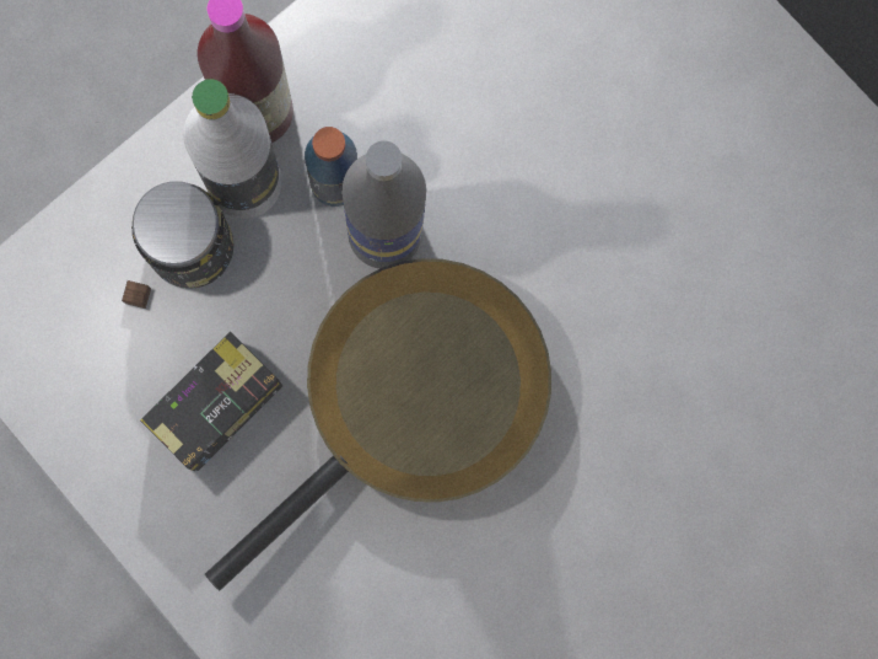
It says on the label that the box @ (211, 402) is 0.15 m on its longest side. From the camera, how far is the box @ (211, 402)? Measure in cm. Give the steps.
Actual size = 15.0 cm (as stated)
Edges: (167, 447), (256, 357)
Size in pixels = √((256 - 167)² + (447 - 357)²) = 127 px
Focal length ≈ 1480 px
Depth = focal length × actual size / size in pixels = 1480 × 15.0 / 127 = 174.8 cm
